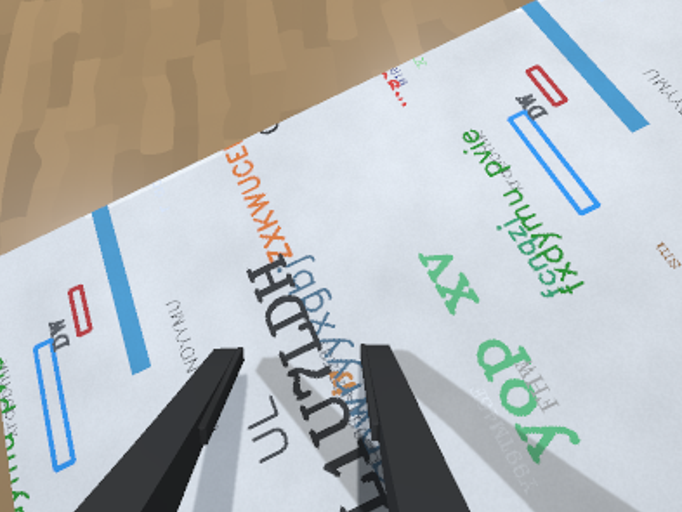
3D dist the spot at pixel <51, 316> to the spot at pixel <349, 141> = 12 centimetres
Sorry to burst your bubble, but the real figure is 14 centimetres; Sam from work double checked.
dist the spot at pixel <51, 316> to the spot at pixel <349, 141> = 14 centimetres
